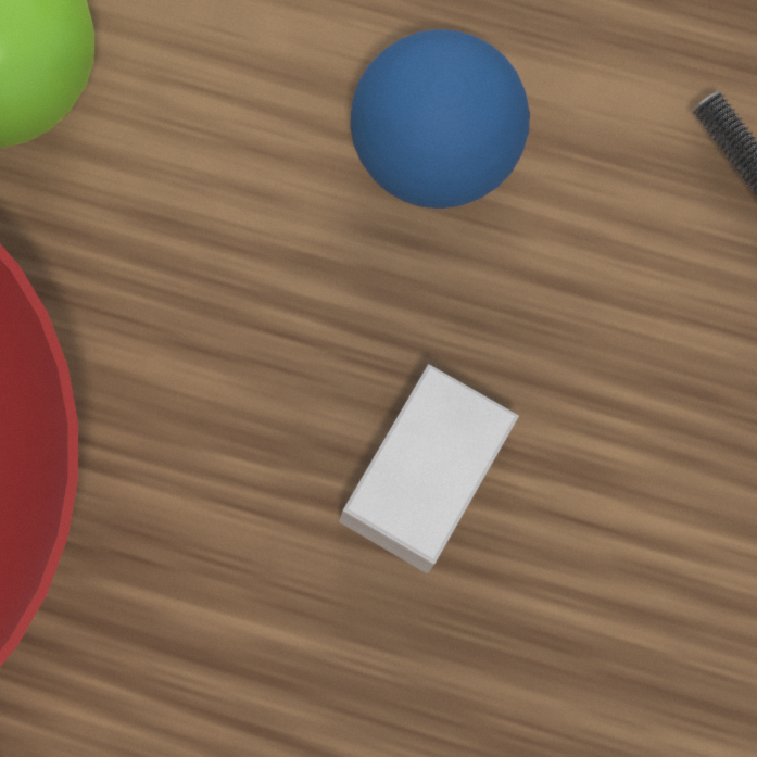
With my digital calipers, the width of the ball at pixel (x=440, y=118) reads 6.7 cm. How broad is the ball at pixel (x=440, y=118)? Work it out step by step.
True size ≈ 6.7 cm, as given
There's nothing to calculate: the width is 6.7 cm.
